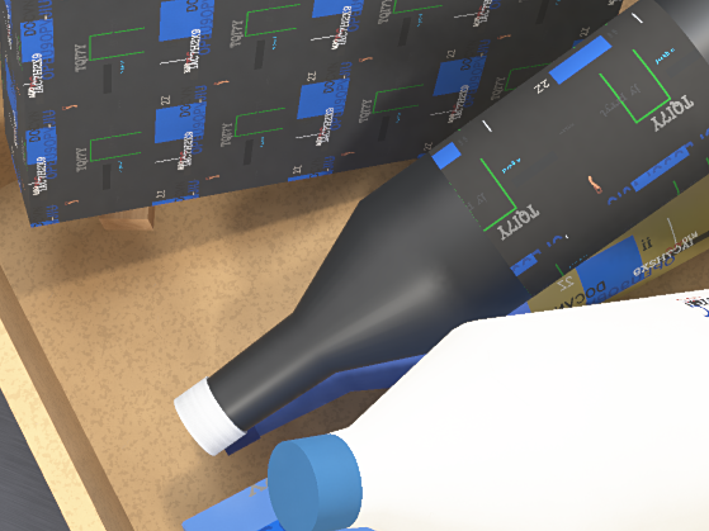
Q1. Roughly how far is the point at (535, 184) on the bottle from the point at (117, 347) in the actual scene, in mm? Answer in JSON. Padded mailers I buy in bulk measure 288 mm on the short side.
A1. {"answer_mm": 261}

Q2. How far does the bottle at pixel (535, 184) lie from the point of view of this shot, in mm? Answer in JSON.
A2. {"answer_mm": 694}

